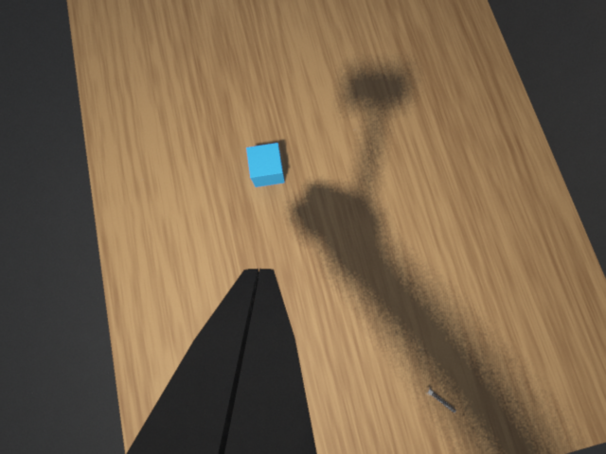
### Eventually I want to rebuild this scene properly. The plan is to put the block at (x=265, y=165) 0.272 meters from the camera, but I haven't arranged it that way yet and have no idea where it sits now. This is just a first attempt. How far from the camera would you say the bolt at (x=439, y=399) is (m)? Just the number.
0.341

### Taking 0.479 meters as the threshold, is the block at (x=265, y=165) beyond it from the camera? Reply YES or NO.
NO

